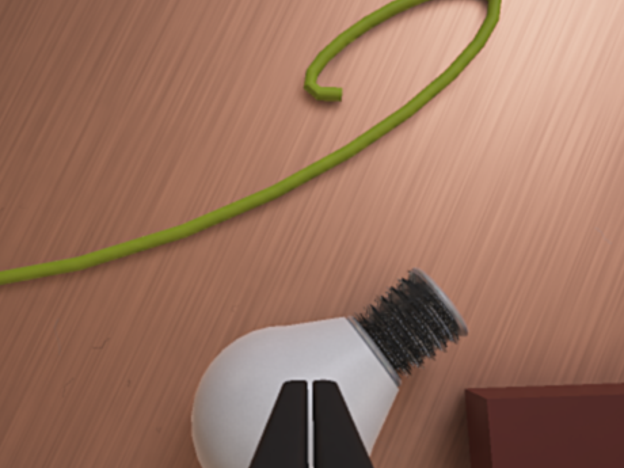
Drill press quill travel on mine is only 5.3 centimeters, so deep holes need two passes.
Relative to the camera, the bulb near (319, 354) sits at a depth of 16.3 centimeters.
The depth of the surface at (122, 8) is 22.6 centimeters.
